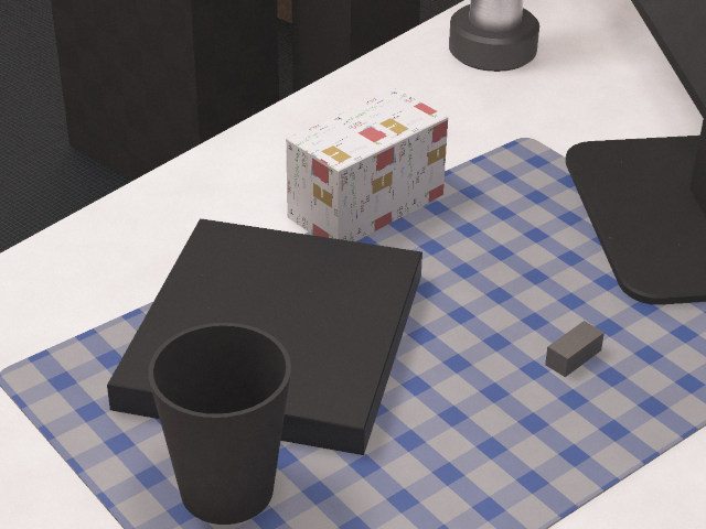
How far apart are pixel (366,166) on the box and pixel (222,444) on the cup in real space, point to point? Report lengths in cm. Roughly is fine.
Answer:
33 centimeters.
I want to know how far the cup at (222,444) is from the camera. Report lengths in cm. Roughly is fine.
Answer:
81 centimeters.
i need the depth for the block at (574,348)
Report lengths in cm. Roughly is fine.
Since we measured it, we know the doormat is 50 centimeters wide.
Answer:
98 centimeters.
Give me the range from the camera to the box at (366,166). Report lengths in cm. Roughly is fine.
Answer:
107 centimeters.
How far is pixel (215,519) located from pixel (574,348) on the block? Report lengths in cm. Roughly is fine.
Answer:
29 centimeters.
